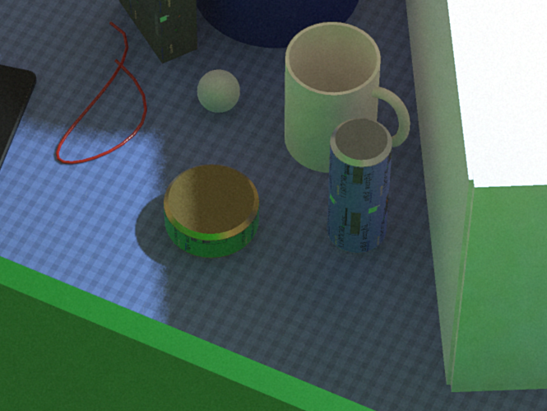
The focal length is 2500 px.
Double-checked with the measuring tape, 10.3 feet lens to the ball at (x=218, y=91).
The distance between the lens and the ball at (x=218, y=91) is 10.3 feet.
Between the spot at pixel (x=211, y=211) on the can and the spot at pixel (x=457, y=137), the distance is 1.4 feet.
